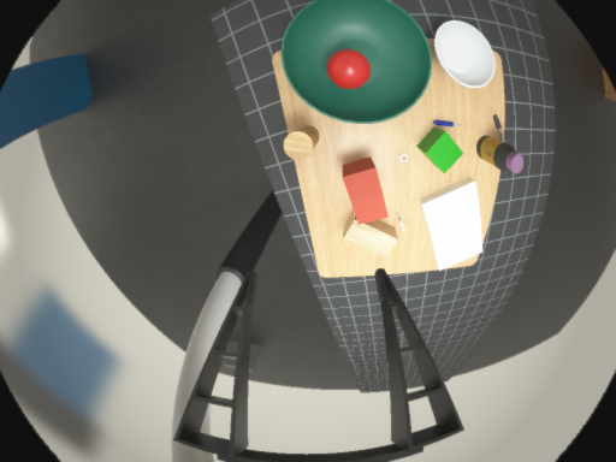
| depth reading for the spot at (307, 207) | 39.5cm |
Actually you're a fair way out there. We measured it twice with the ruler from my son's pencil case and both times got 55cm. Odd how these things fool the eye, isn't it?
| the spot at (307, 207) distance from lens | 55cm |
